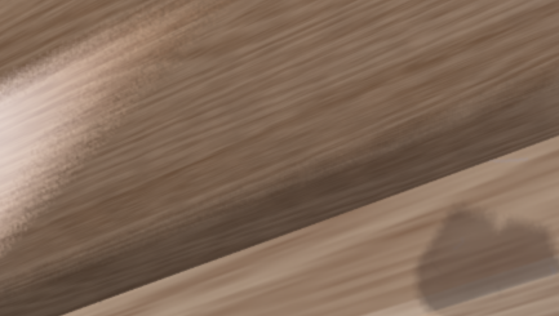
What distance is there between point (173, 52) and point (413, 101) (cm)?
29.2 cm
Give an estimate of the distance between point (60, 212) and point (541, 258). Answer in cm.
104.7 cm
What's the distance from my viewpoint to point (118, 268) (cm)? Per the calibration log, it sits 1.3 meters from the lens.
130 cm
